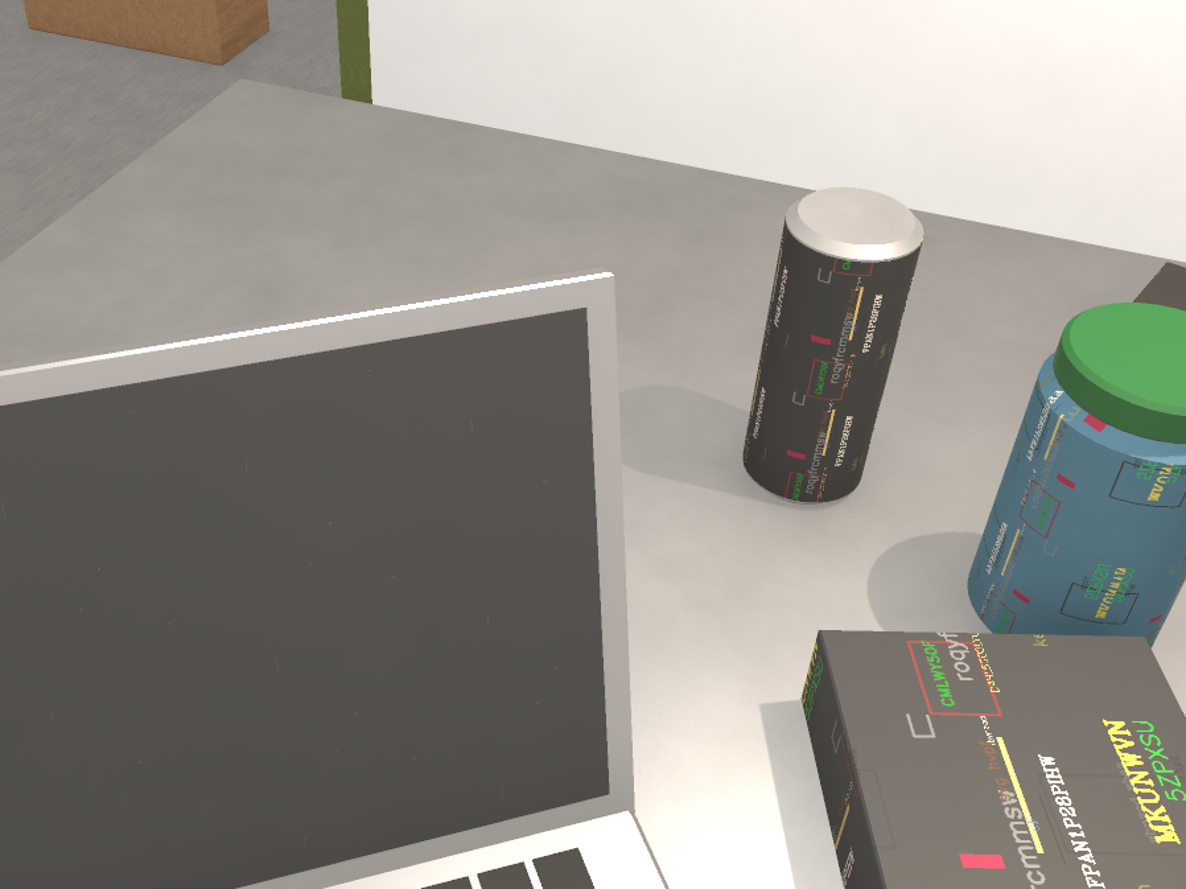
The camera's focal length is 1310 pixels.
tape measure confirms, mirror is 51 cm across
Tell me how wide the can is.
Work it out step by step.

Distance from the camera ≈ 53.8 cm
Endpoints: (765, 329), (891, 361)
Apparent span = √((891 - 765)² + (361 - 329)²) = 130 px
Actual span = distance from the camera × apparent span / focal length = 53.8 × 130 / 1310 = 5.3 cm
